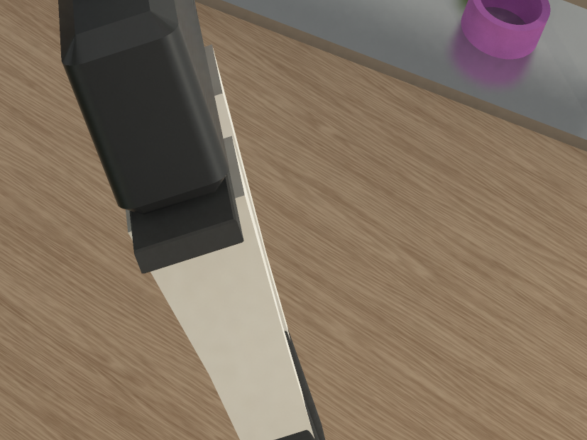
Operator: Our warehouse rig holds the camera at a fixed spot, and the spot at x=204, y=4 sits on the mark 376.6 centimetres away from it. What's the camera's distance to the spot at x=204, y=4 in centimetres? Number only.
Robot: 376.6
